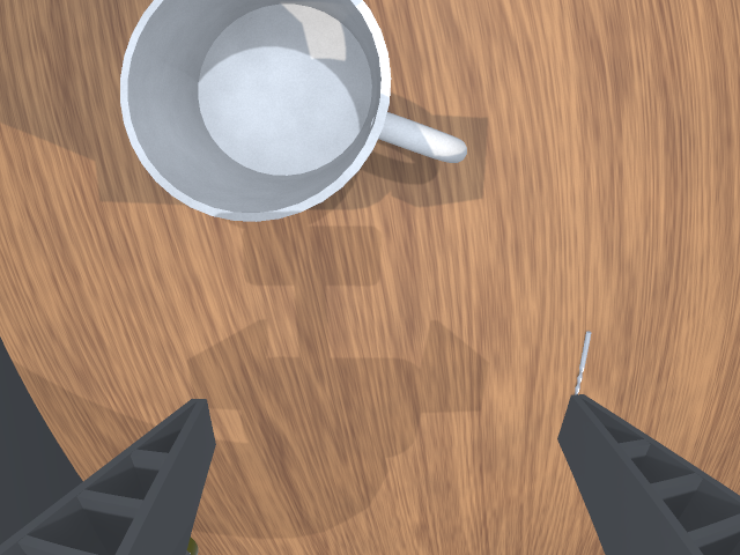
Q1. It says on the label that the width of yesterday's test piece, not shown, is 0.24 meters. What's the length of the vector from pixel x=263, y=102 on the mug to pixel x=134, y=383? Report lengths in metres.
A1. 0.194

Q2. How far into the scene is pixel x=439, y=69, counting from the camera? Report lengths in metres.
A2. 0.203

